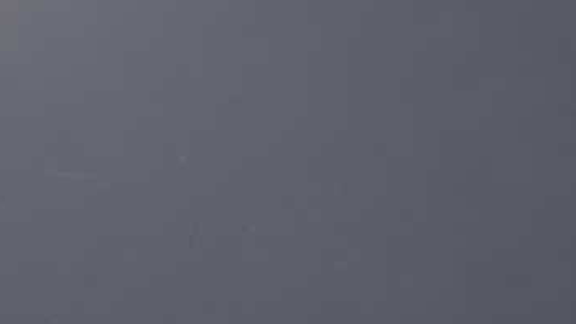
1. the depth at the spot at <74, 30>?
250 mm
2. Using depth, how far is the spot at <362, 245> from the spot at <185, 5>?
93 mm
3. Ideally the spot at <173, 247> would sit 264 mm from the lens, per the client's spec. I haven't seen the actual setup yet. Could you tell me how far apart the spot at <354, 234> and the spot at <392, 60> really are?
57 mm
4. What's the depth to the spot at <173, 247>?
273 mm
